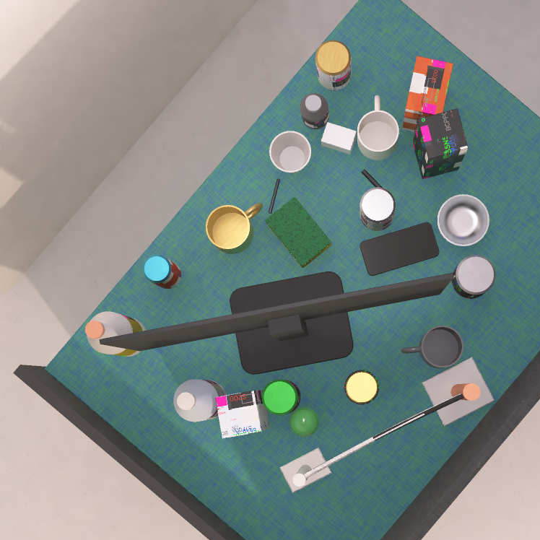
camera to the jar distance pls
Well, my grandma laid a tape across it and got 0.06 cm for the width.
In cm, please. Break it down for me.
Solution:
0.06 cm can't be right, so I'll go by the picture.
Actual size ~ 6.1 cm
Endpoints: (349, 375), (373, 399)
Size in pixels = sqrt((373 - 349)**2 + (399 - 375)**2) = 34 px
Focal length ~ 1240 px
Distance = focal length * actual size / size in pixels = 1240 * 6.1 / 34 = 222.5 cm
